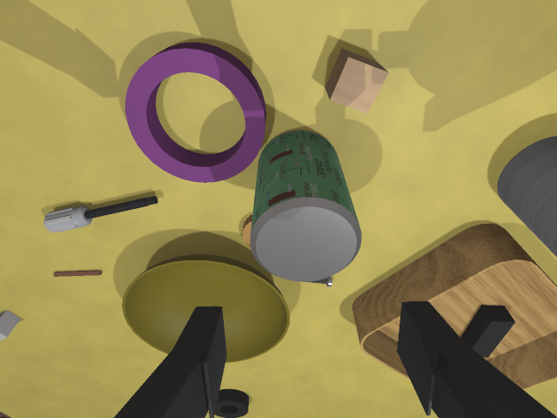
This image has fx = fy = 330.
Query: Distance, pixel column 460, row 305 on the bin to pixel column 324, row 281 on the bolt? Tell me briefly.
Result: roughly 18.5 cm
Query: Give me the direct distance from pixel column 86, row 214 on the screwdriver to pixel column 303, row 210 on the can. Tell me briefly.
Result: The distance is about 23.6 cm.
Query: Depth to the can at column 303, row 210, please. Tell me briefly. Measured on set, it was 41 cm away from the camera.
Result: 41 cm.
